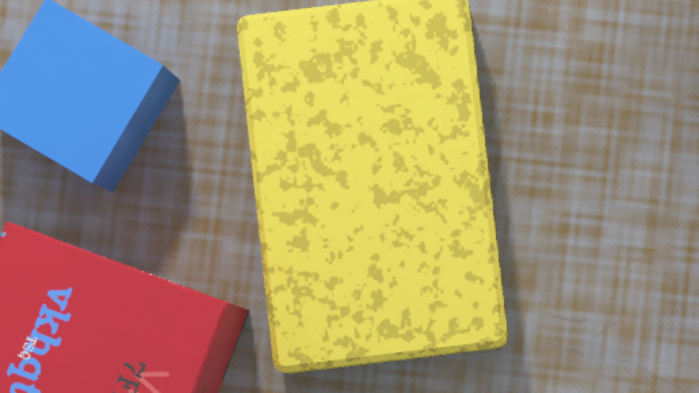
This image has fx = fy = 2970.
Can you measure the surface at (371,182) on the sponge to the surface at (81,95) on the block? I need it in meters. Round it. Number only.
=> 0.1
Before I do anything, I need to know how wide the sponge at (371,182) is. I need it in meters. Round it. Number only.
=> 0.07
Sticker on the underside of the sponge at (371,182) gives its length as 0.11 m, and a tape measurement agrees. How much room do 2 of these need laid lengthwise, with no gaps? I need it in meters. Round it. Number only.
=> 0.22
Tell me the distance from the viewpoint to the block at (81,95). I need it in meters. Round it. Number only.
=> 0.89
